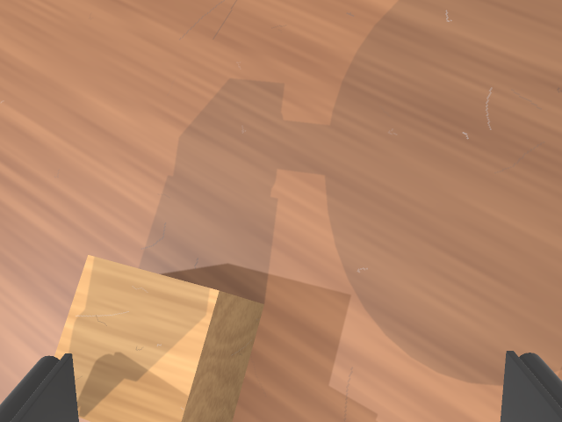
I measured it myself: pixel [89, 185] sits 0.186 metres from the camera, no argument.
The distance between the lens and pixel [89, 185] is 0.186 metres.
